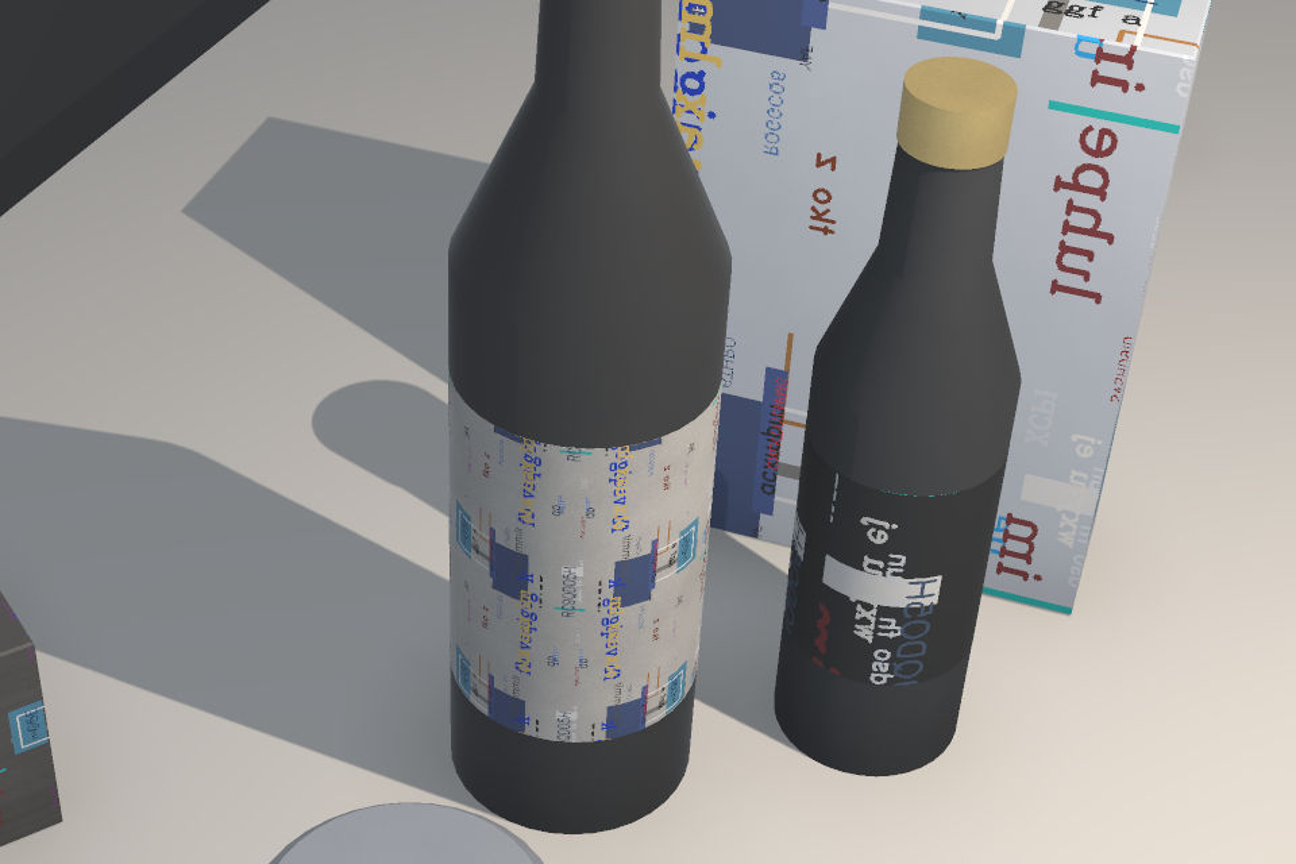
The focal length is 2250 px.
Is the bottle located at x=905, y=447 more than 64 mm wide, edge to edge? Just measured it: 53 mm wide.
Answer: nope
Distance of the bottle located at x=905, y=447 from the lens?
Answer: 572 mm
